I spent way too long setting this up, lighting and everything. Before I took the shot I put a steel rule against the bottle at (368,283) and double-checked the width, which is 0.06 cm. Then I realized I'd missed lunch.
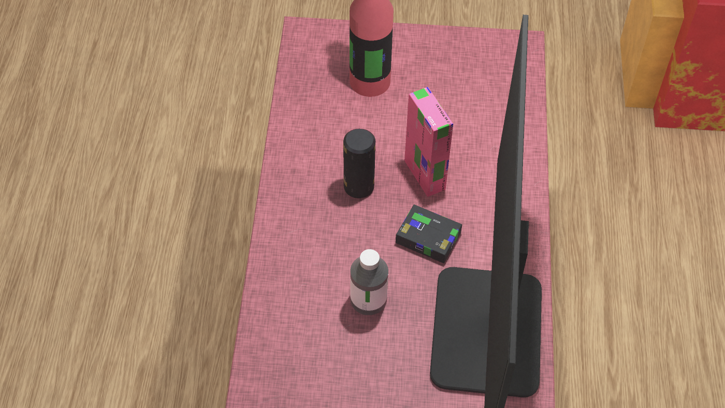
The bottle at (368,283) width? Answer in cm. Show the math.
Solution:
0.06 cm can't be right, so I'll go by the picture.
Depth: about 177.6 cm
Endpoints: (350, 282), (387, 282)
Size in the image = 387 - 350 = 37 px
Focal length: about 1140 px
Actual size = depth * size in the image / focal length = 177.6 * 37 / 1140 = 5.8 cm
